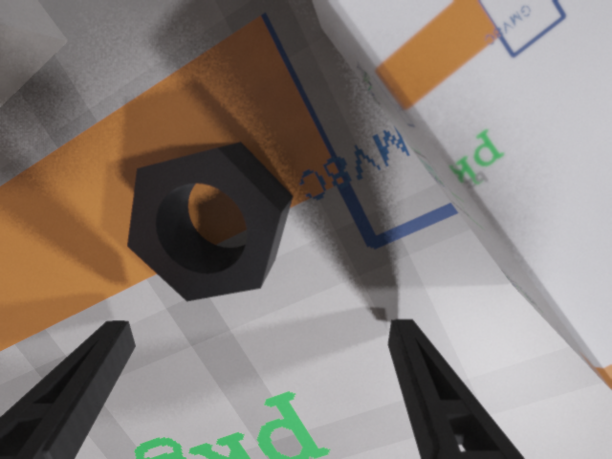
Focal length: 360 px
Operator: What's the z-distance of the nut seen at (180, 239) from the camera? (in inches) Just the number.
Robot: 3.5
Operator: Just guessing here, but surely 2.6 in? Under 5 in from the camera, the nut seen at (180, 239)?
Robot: Yes
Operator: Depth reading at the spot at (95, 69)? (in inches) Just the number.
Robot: 3.5
